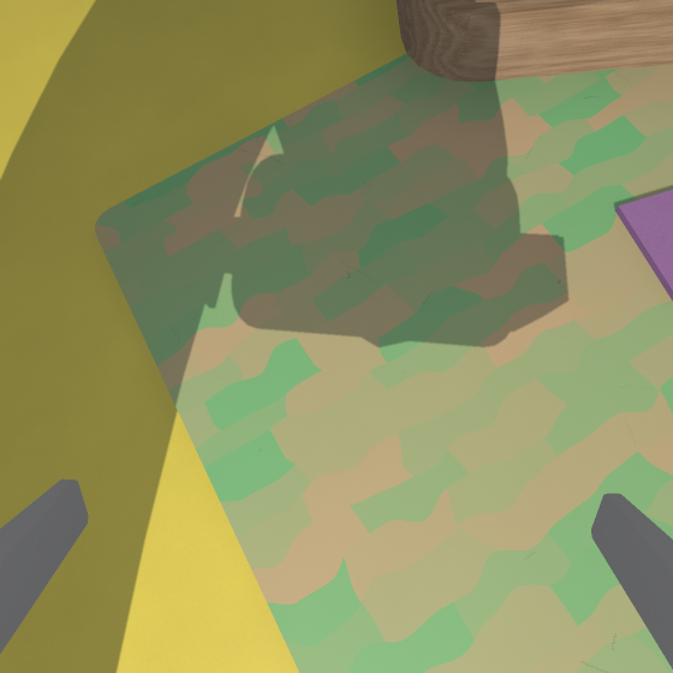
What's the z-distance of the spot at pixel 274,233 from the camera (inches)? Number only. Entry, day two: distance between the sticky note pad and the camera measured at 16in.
6.9
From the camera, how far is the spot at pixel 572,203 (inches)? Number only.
6.7
